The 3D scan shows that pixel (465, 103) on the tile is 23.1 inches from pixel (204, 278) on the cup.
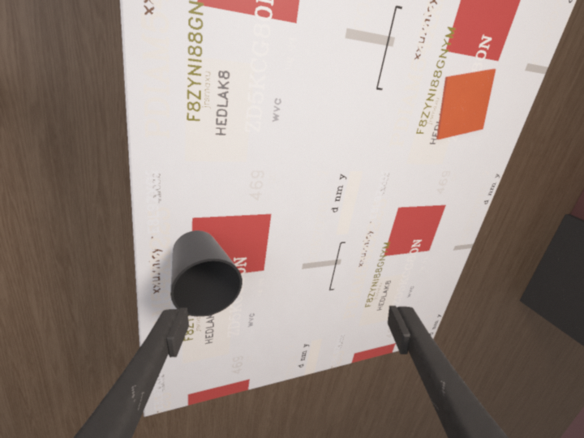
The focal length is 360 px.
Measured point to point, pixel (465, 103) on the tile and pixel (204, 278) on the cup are 23.1 inches apart.
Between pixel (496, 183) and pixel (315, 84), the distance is 21.6 inches.
